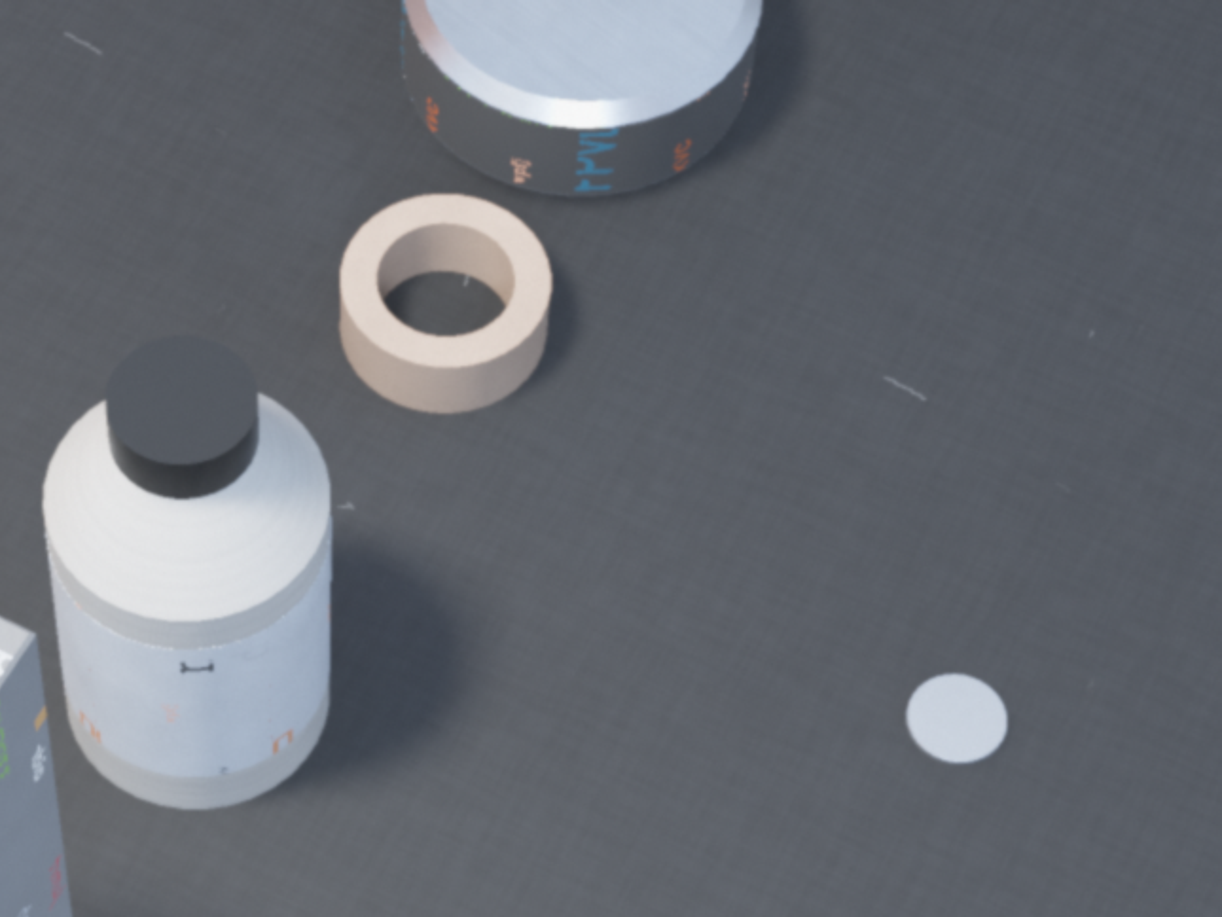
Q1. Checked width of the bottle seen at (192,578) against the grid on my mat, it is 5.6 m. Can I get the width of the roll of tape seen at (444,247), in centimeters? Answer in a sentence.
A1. I'd estimate 4.7 centimetres.

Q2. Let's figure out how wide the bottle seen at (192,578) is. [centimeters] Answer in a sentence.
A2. 5.6 m can't be right. It looks like about 5.6 centimetres.

